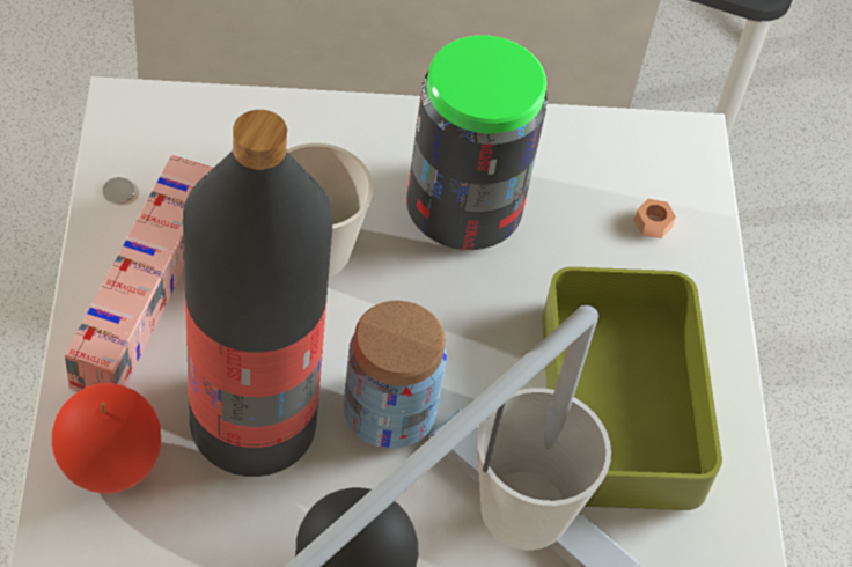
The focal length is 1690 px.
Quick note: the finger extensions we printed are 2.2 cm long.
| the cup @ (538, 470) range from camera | 108 cm |
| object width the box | 5 cm |
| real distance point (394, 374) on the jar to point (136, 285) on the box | 21 cm |
